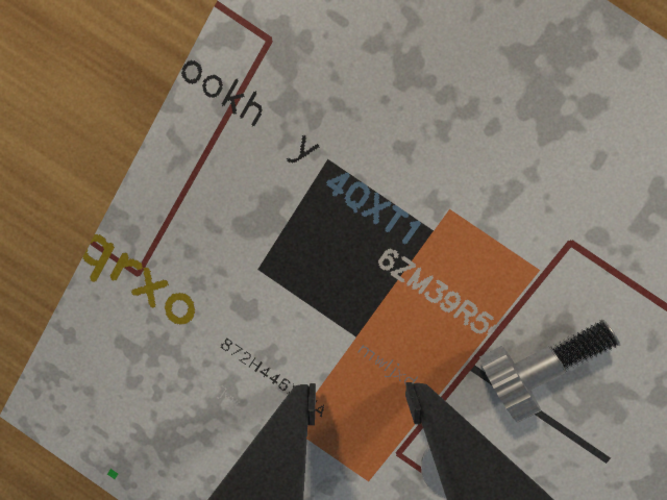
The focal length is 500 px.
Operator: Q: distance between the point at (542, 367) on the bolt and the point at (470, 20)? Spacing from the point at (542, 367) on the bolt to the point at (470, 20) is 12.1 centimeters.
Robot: 12.1 centimeters
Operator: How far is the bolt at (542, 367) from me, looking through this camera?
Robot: About 17.3 centimeters
